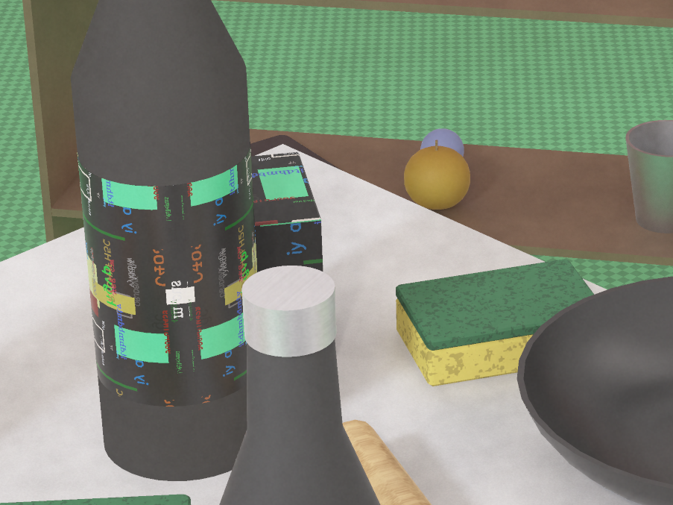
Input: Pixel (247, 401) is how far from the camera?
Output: 79.3 centimetres
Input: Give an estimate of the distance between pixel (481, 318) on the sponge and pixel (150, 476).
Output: 18.3 centimetres
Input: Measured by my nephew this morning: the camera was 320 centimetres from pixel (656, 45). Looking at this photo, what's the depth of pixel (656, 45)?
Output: 320 centimetres
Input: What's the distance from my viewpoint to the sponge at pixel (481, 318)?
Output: 115.5 centimetres
